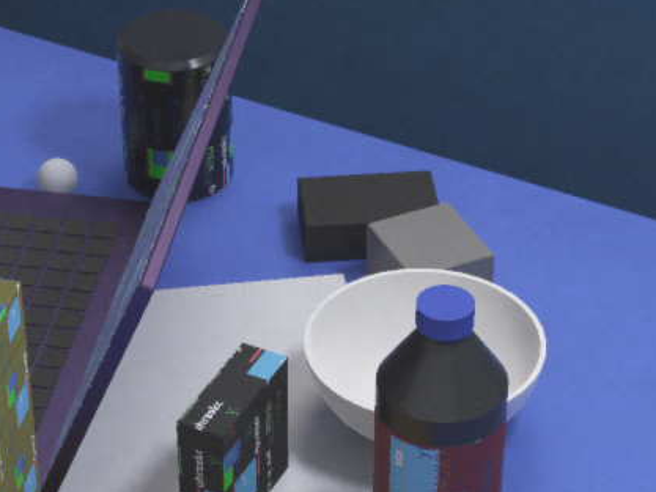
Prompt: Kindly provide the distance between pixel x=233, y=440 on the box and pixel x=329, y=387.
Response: 0.084 metres.

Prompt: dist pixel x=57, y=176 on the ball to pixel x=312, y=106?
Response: 0.391 metres.

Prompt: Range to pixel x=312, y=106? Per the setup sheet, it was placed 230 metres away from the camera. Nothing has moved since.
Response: 230 metres can't be right. It looks like about 1.861 metres.

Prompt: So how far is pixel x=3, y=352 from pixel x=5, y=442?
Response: 0.049 metres.

